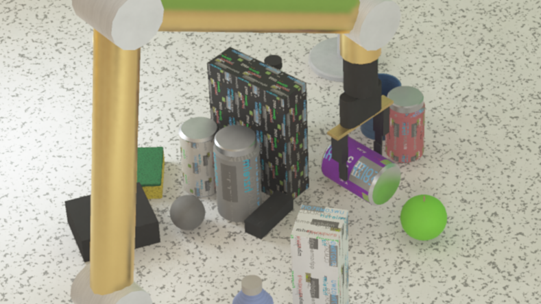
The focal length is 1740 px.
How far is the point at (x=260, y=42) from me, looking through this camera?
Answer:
3.2 meters
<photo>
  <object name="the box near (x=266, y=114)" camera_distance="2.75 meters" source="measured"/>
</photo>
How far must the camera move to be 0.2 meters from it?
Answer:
2.55 meters
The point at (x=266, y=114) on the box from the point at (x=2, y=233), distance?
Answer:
0.47 meters
